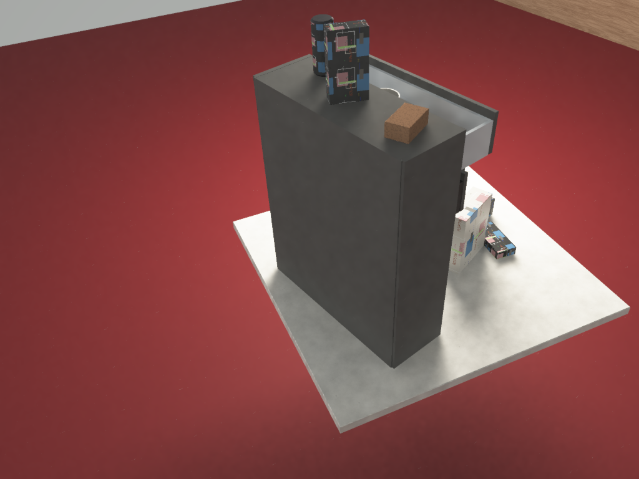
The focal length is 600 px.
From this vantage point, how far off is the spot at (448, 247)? about 4.7 feet
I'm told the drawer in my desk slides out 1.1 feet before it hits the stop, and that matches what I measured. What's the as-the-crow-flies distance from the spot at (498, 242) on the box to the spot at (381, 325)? about 1.9 feet
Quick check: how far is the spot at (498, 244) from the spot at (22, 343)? about 6.8 feet
